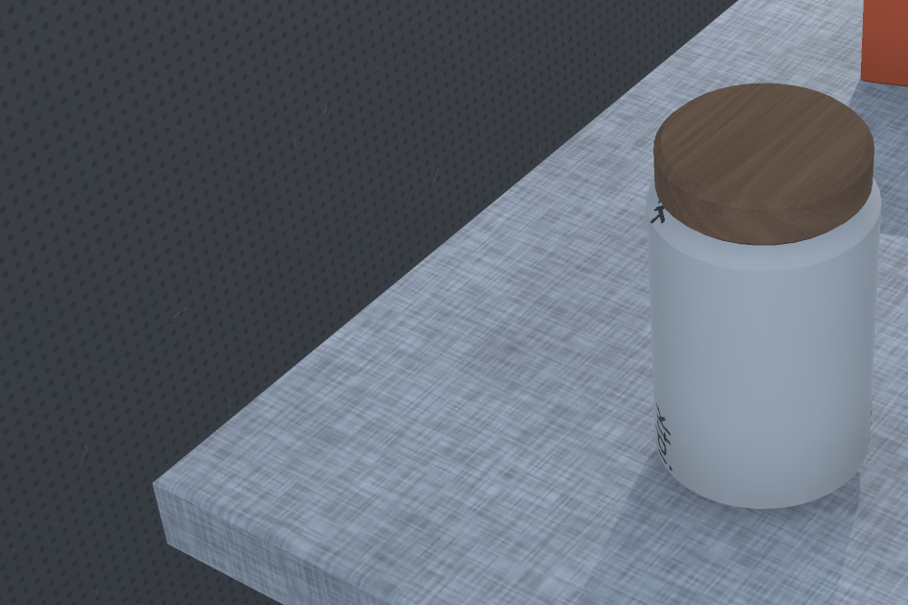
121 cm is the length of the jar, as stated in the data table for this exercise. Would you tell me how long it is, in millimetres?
About 121 mm, going by the photo. Is 121 cm a typo?

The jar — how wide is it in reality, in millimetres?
Approximately 62 mm.

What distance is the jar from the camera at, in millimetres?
Approximately 566 mm.

